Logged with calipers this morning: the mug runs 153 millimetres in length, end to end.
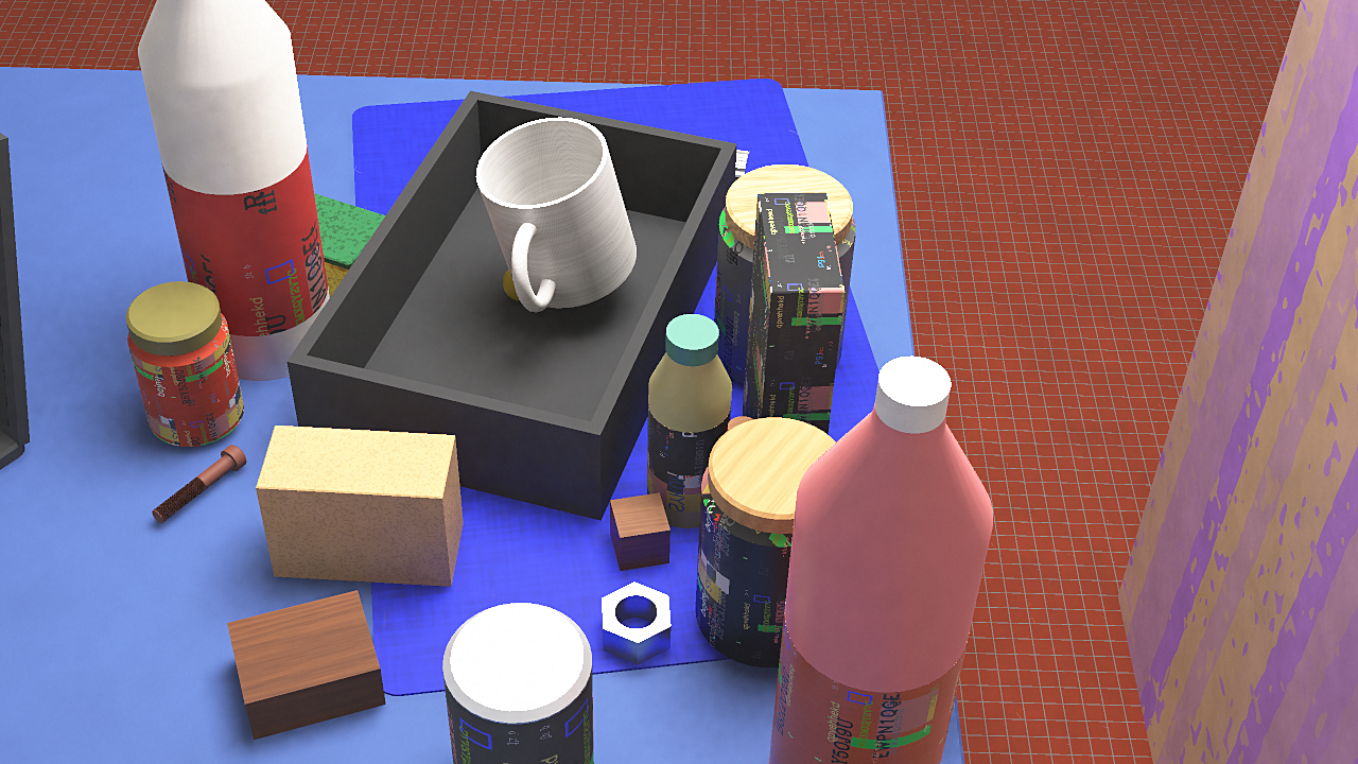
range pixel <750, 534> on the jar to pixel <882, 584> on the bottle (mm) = 220
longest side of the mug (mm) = 153
